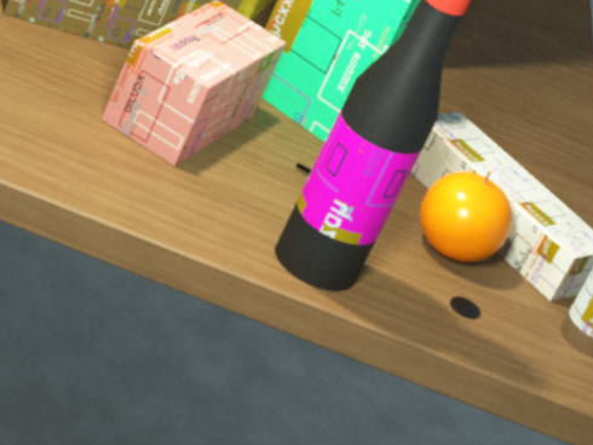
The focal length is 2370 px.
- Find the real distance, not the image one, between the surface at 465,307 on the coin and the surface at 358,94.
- 0.2 metres
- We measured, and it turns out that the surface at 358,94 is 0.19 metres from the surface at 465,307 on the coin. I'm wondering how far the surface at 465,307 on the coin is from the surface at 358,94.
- 0.19 metres
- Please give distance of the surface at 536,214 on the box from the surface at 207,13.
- 0.27 metres
